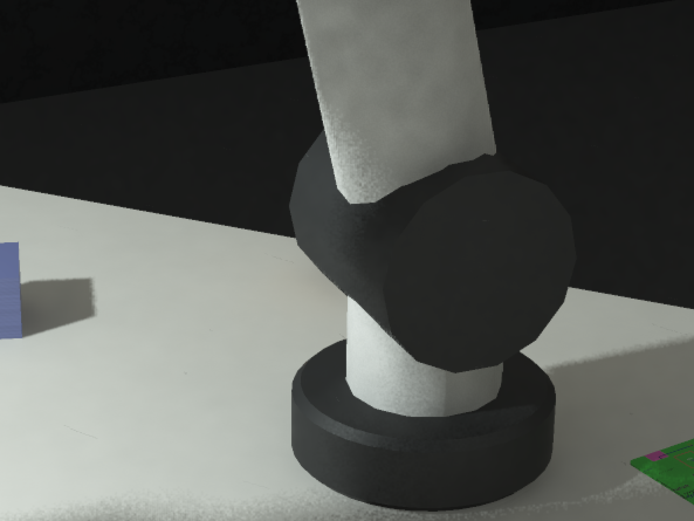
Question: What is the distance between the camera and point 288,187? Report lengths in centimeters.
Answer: 332.8 cm.

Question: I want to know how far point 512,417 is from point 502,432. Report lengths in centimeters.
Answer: 1.4 cm.

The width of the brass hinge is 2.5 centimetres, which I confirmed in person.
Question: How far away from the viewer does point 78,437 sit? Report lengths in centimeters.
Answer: 94.2 cm.

